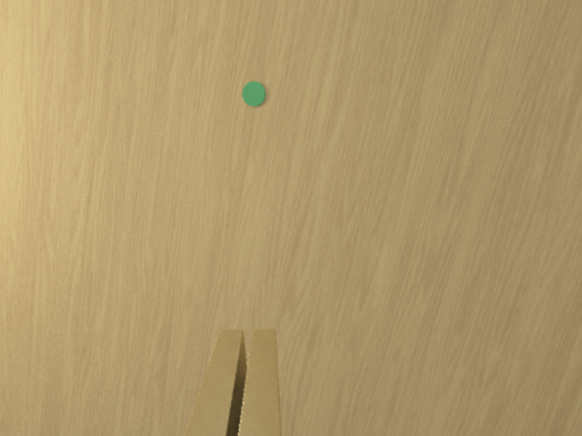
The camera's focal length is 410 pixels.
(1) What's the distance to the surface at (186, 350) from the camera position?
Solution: 41.2 cm.
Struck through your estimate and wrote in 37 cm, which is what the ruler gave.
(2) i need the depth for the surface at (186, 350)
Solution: The camera is 37 cm from the surface at (186, 350).
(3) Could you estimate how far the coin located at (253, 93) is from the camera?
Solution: It's 31.4 cm away.
